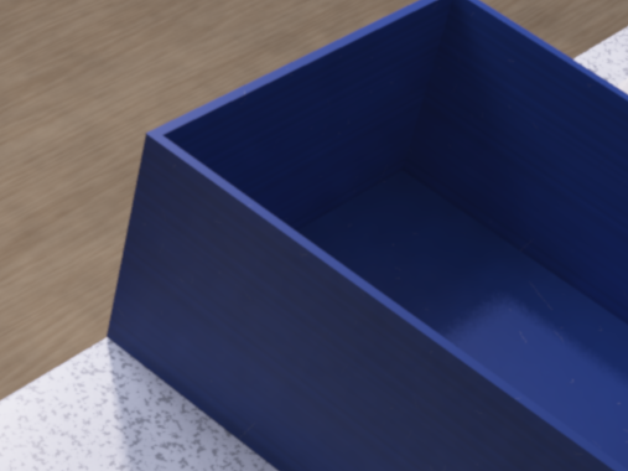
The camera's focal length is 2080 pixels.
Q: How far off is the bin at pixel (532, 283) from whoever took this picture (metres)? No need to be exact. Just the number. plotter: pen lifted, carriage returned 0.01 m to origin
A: 0.72
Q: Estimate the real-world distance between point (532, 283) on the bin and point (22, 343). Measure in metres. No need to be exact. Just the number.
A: 1.02
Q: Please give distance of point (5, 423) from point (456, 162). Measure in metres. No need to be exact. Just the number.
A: 0.2
